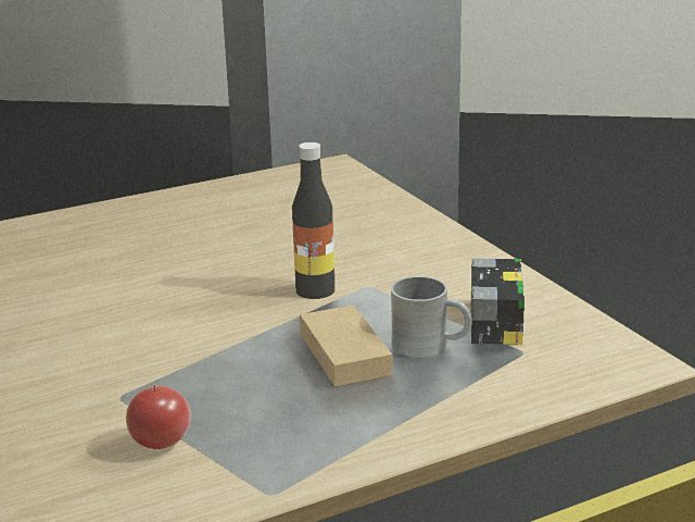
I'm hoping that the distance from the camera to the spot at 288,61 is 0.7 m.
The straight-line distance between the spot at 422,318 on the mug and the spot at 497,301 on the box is 0.1 m.
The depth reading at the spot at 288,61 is 2.8 m.
